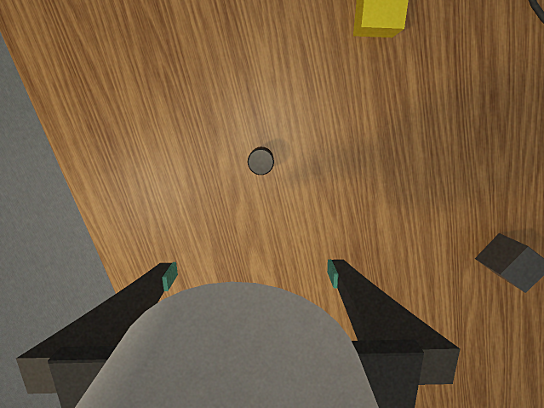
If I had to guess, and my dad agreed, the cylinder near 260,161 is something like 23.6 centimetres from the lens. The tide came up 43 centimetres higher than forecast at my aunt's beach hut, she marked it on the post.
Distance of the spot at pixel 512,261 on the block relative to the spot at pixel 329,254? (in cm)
approximately 16 centimetres
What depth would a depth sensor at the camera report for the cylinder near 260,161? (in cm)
approximately 22.6 centimetres
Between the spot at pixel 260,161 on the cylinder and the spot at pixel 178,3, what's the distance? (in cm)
approximately 14 centimetres
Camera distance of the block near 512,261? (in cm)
approximately 24.5 centimetres
